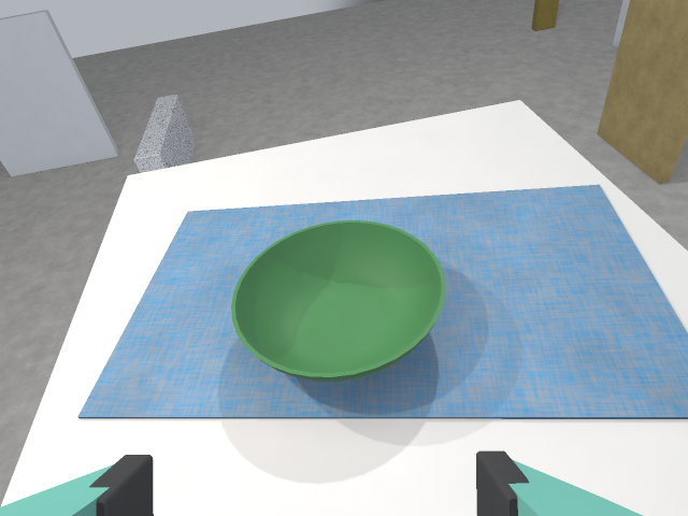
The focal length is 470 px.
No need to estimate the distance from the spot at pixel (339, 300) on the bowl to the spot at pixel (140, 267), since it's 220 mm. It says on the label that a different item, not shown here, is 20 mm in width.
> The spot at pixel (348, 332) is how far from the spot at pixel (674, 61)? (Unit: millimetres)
1869 mm
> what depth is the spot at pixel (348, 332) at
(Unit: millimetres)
371 mm
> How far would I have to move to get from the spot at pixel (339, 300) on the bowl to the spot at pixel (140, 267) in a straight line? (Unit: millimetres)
220 mm
